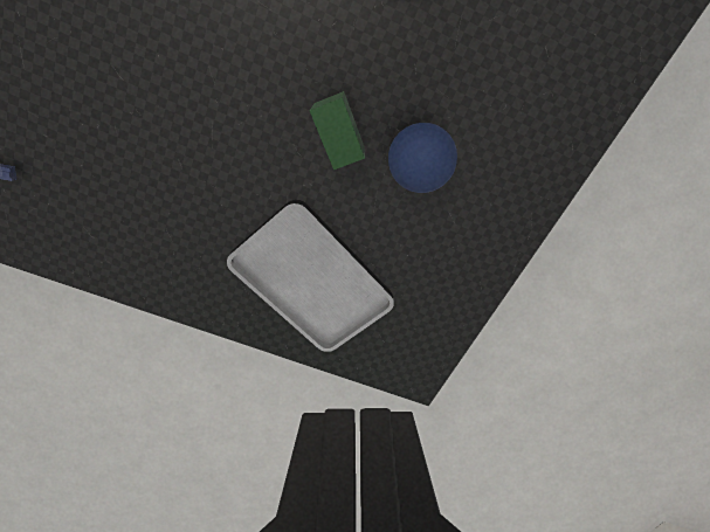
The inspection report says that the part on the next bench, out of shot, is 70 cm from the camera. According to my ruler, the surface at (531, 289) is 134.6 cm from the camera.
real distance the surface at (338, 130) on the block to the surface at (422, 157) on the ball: 6.5 cm
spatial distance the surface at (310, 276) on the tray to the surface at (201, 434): 146.4 cm
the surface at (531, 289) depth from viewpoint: 134.6 cm
